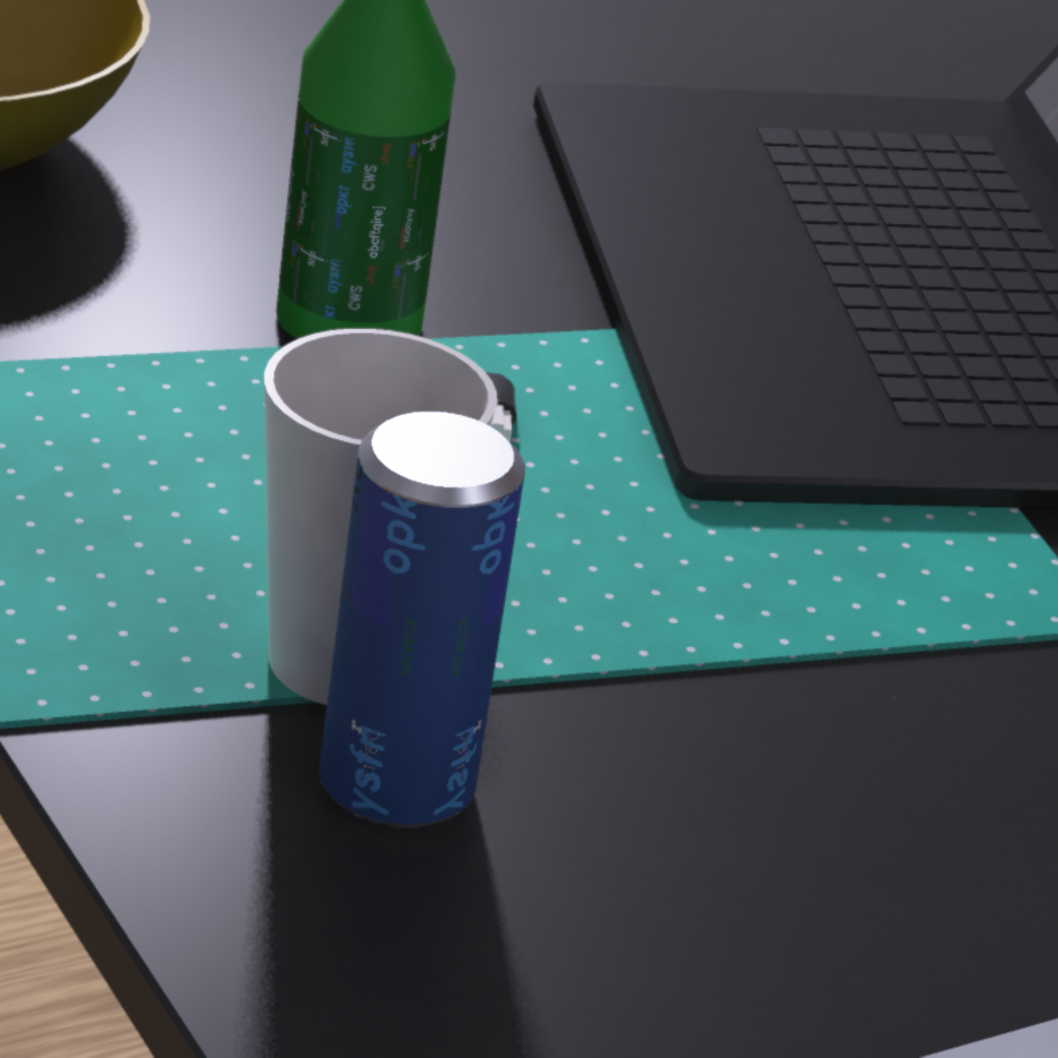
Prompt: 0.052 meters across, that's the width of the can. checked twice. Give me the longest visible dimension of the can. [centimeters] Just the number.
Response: 14

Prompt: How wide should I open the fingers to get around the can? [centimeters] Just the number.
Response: 5.2

